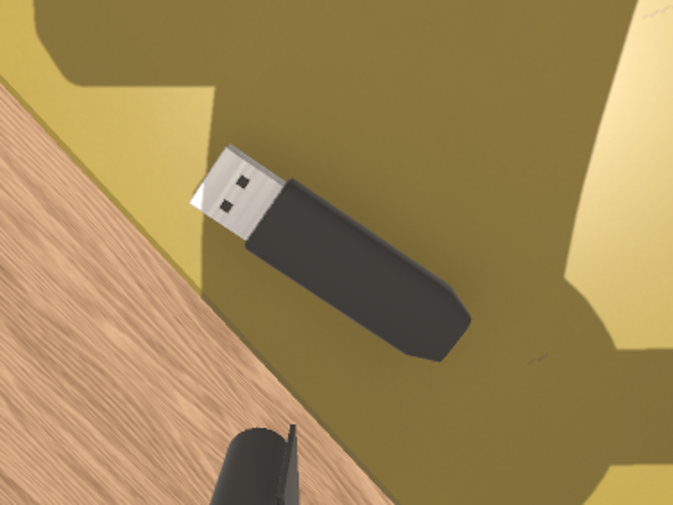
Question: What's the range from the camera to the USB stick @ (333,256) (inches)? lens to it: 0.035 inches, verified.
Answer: I think there's been a mix-up: it looks like 5.5 inches, not 0.035 inches.

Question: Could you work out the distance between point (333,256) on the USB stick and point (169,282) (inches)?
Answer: Approx. 29.4 inches

